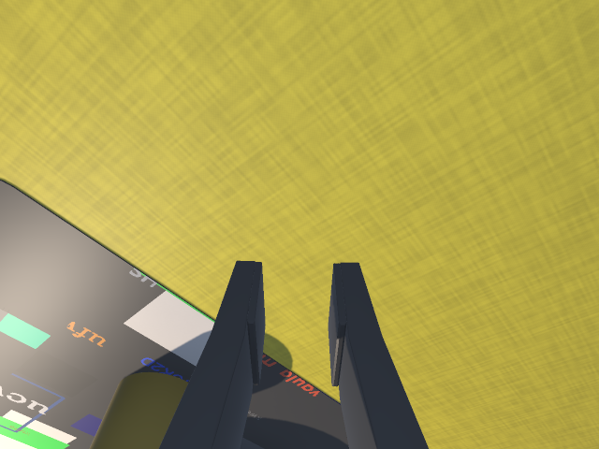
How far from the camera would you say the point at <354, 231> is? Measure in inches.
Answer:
5.9 inches
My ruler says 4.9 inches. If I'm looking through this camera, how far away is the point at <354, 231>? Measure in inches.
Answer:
4.9 inches
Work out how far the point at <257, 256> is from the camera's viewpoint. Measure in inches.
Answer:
5.2 inches
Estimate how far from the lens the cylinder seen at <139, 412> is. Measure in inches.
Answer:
6.3 inches
